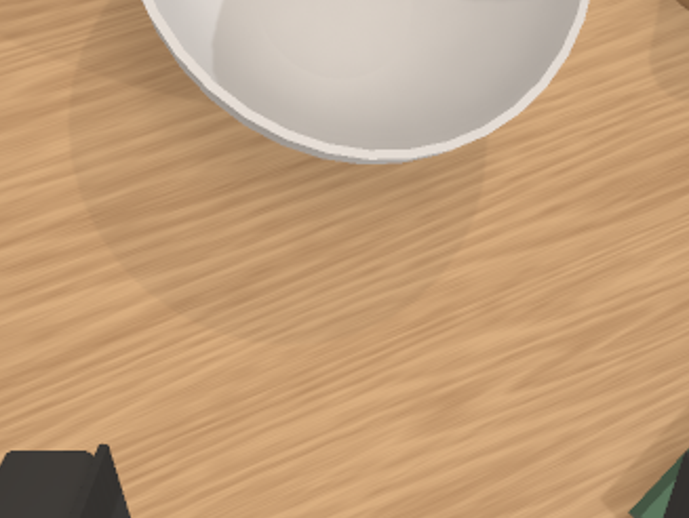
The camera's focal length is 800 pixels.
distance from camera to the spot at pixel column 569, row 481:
32 centimetres
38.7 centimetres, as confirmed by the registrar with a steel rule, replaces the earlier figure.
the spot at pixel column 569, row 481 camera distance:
38.7 centimetres
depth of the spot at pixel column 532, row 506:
38.1 centimetres
